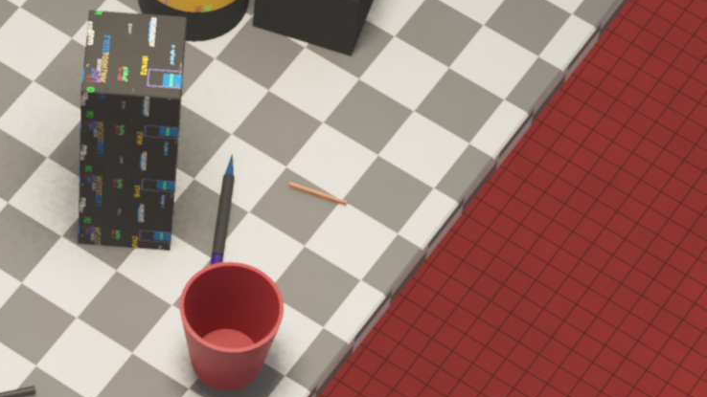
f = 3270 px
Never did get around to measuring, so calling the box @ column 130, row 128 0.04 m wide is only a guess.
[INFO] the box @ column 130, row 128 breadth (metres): 0.07
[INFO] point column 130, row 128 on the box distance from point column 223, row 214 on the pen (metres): 0.17
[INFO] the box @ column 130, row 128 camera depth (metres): 2.3
